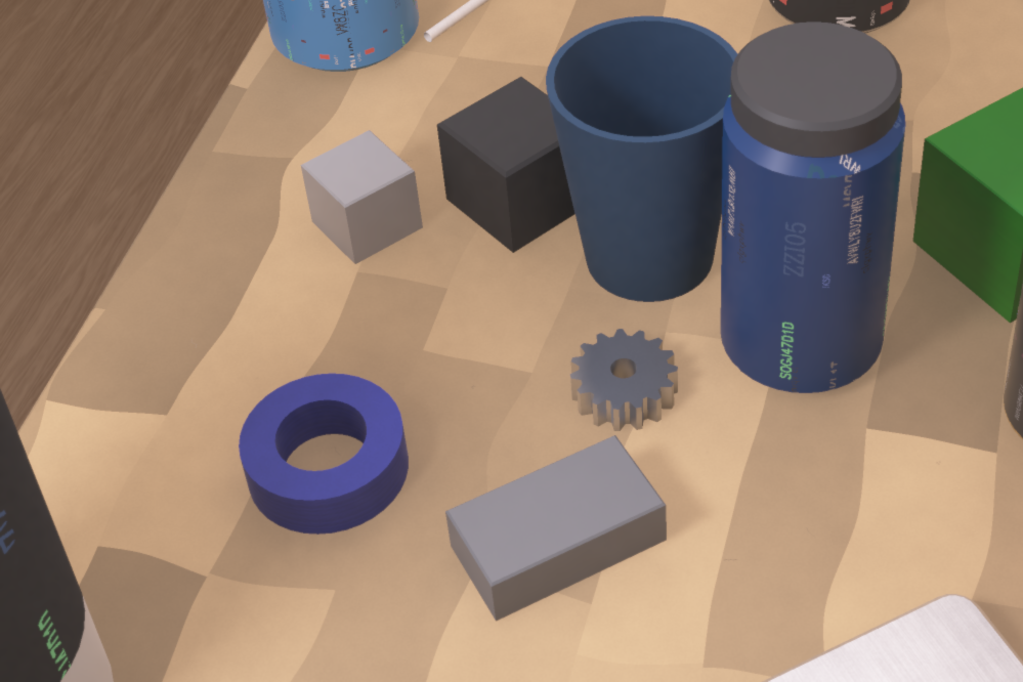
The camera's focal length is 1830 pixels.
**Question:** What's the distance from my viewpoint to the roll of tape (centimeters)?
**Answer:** 62.3cm

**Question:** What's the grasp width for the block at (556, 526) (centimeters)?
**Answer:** 4cm

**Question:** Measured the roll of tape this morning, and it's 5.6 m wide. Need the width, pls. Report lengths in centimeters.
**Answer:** That 5.6 m doesn't fit this picture. I'd estimate 5.6cm.

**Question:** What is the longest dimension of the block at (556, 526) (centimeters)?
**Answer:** 6.8cm

